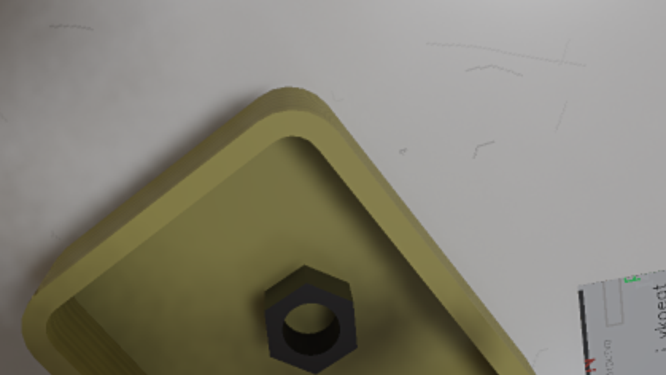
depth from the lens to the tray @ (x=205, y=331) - 18 cm
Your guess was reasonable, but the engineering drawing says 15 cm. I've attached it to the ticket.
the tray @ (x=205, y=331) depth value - 15 cm
